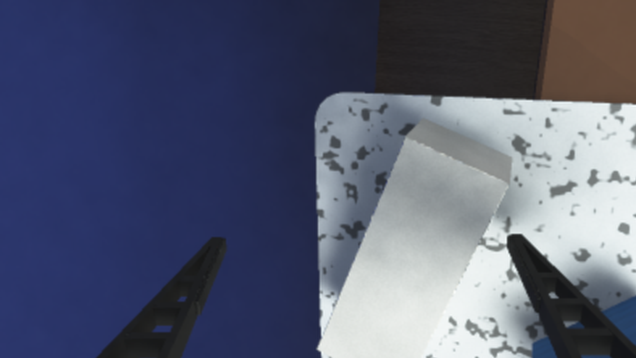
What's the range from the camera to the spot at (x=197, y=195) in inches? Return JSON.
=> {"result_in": 21.3}
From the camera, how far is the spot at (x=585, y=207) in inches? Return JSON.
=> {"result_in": 7.1}
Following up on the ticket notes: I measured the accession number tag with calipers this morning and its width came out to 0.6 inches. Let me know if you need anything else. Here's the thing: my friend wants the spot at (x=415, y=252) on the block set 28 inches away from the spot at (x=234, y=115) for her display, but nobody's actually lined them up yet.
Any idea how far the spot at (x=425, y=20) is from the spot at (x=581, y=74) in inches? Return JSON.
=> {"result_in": 36}
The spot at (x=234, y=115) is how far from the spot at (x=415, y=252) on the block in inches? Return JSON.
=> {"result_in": 17.2}
